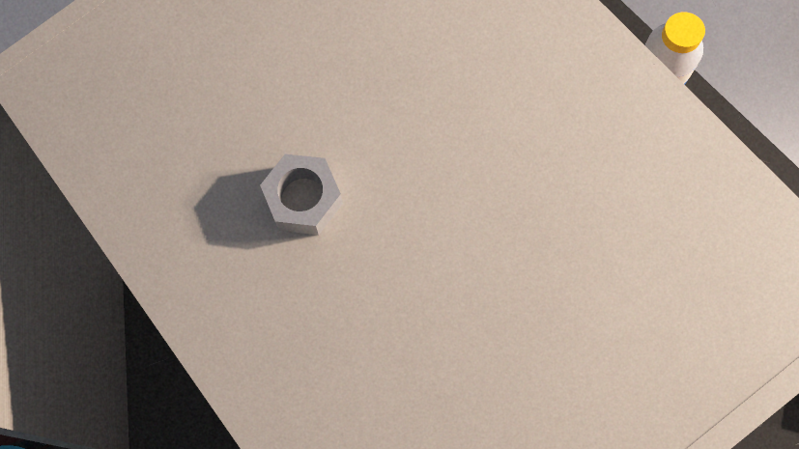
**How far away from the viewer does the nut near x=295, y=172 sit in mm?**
604mm

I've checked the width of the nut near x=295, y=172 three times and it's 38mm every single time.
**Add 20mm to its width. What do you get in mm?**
58mm

